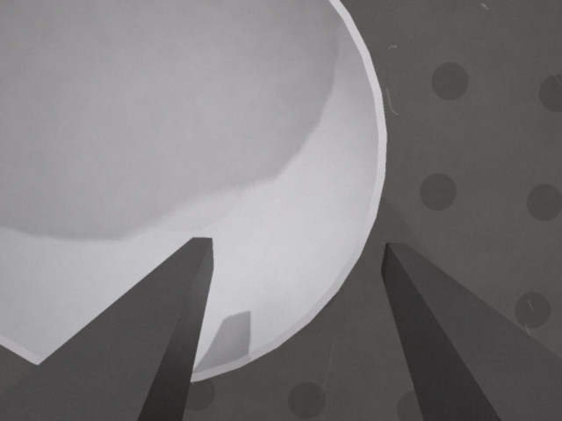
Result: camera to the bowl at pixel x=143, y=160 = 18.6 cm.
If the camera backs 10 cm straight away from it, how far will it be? That would be 28.6 cm.
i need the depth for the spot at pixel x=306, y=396 The camera is 19.5 cm from the spot at pixel x=306, y=396.
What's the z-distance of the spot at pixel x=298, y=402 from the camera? 19.5 cm from the camera.
